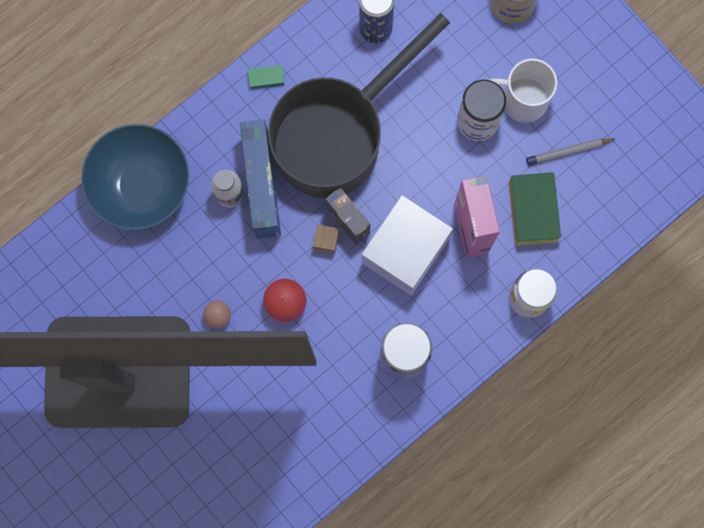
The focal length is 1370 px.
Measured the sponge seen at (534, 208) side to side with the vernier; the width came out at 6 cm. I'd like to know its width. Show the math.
Physical span: about 6.0 cm (given)
Answer: 6.0 cm
